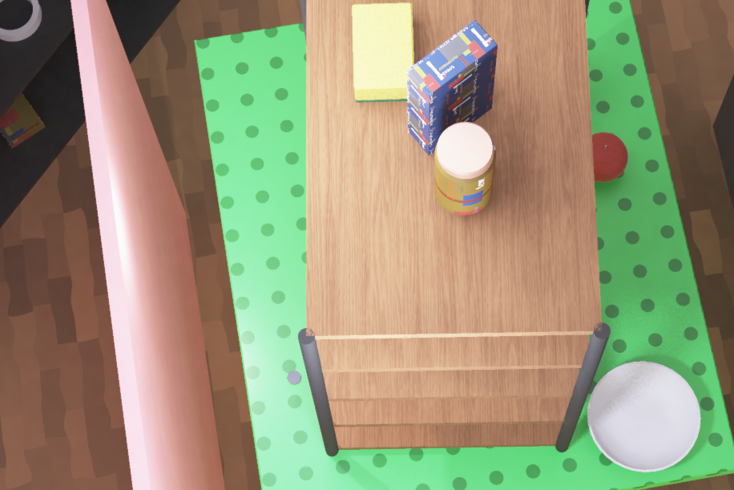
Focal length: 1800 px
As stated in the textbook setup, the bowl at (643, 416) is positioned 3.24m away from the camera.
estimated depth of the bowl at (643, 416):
3.24m
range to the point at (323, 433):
3.06m
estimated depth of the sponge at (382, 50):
2.6m
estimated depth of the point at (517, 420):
3.04m
